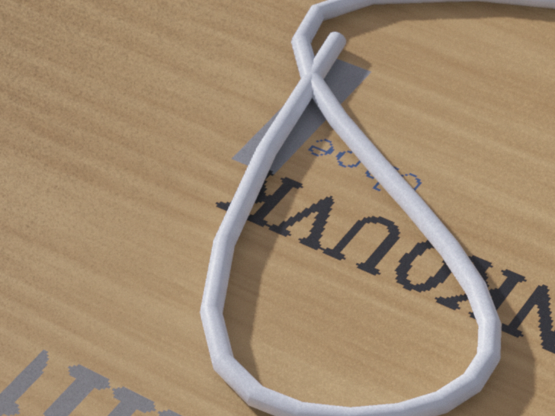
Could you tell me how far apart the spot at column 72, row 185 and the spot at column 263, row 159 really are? Approx. 48 mm
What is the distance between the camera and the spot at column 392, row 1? Approx. 482 mm
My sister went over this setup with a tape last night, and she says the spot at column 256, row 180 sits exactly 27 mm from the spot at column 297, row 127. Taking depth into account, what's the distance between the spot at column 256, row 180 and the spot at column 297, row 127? 27 mm
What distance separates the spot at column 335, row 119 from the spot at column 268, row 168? Approx. 23 mm
